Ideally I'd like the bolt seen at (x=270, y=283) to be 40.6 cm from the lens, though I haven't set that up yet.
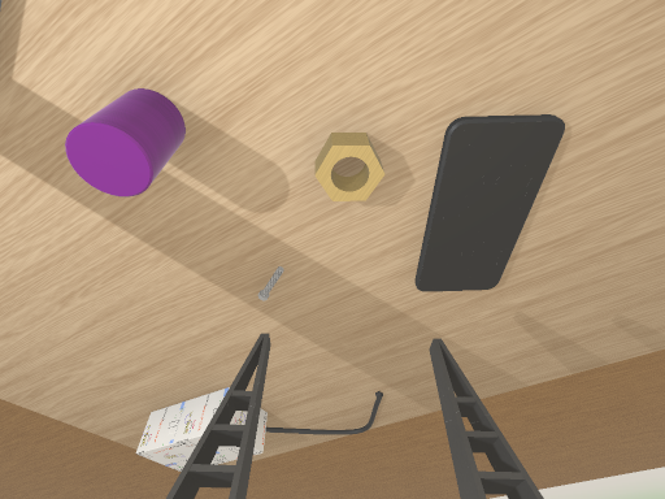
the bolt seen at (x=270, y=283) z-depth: 29.2 cm
